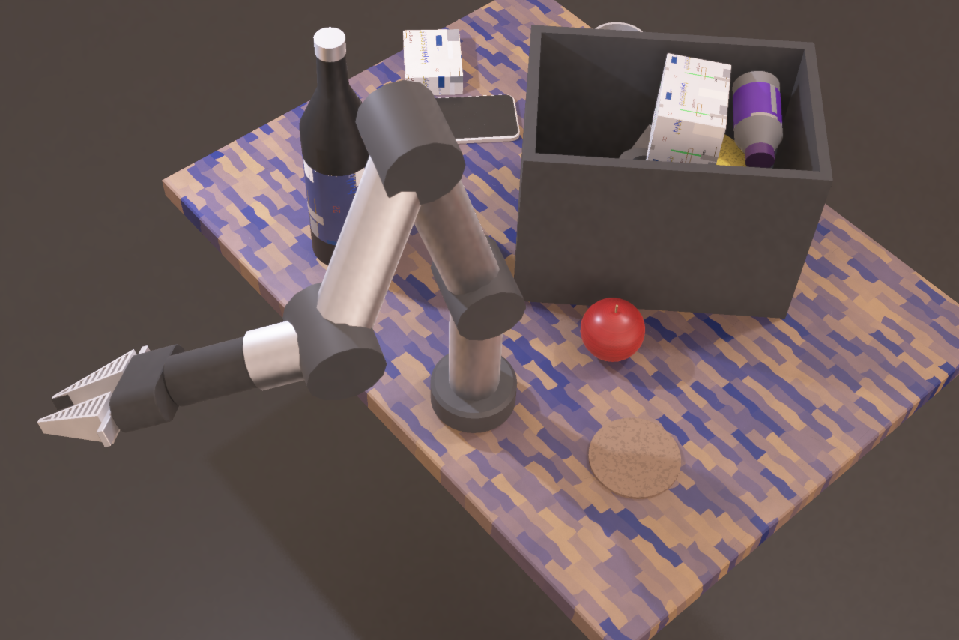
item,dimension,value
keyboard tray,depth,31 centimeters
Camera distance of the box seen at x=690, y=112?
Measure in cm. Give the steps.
Actual size ≈ 7.0 cm
Edge pixels: (656, 106), (726, 119)
Size in the image = sqrt((726 - 656)^2 + (119 - 106)^2) = 71 px
Focal length ≈ 1340 px
Depth = focal length * actual size / size in the image = 1340 * 7.0 / 71 = 132.1 cm
